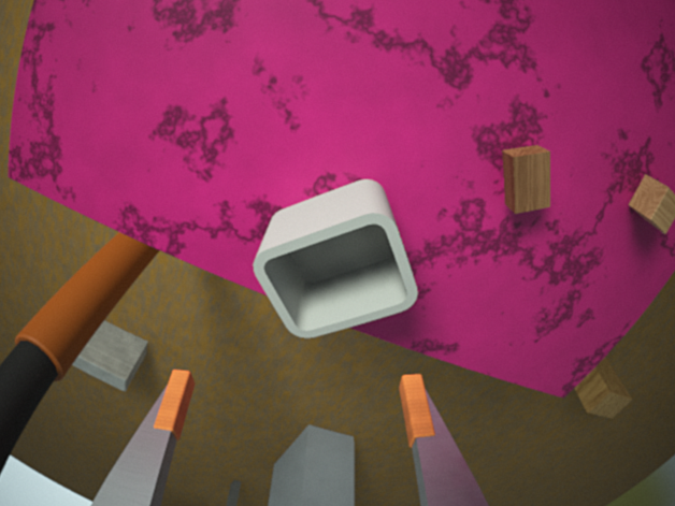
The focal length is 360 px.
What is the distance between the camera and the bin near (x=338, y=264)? 300mm
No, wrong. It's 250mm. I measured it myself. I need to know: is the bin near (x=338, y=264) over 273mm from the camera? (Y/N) N
